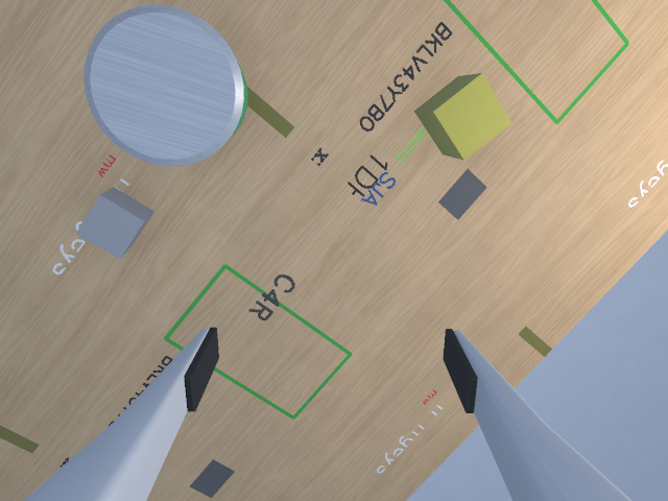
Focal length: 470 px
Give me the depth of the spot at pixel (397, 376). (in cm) approximately 42 cm
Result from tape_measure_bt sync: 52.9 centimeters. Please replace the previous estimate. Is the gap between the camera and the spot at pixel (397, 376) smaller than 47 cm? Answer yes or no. no
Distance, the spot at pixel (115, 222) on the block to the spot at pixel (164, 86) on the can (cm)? approximately 15.9 cm
